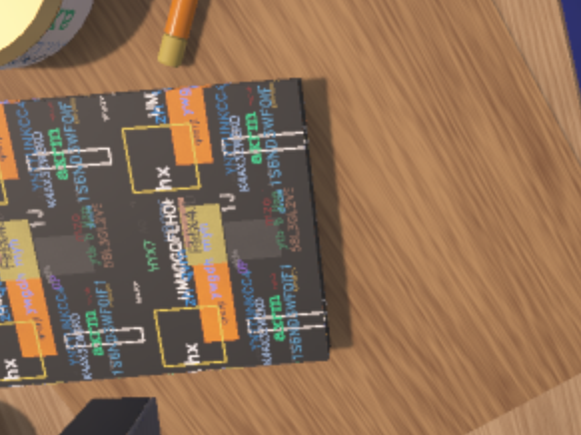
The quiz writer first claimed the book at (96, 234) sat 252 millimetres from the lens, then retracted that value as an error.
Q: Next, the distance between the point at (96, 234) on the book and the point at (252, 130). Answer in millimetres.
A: approx 77 millimetres
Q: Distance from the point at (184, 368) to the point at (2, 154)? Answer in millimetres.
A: Estimated: 112 millimetres.
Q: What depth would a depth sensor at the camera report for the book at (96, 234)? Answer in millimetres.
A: Close to 285 millimetres.
